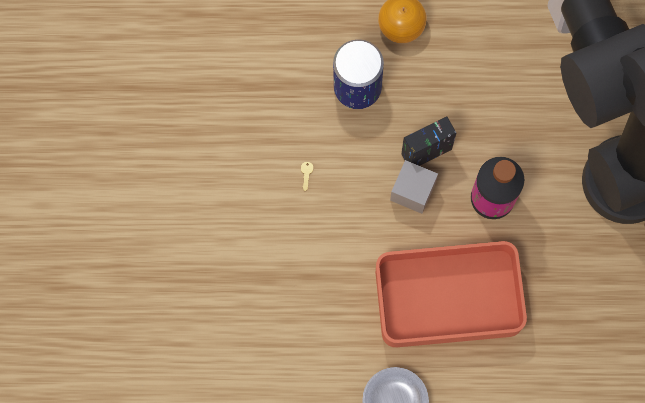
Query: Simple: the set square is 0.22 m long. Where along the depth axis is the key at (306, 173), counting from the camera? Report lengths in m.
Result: Depth: 1.96 m.
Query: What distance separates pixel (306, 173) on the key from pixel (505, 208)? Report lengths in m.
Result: It comes to 0.31 m.
